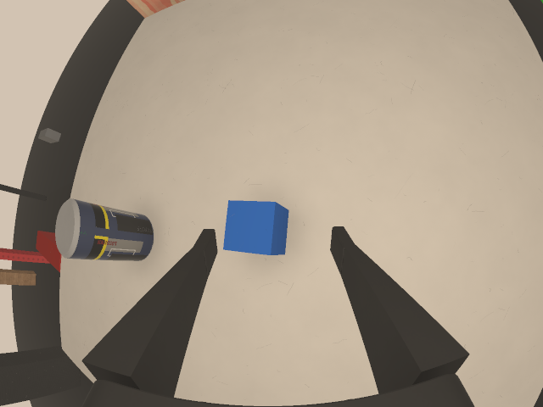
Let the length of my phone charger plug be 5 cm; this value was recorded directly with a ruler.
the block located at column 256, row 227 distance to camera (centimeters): 21
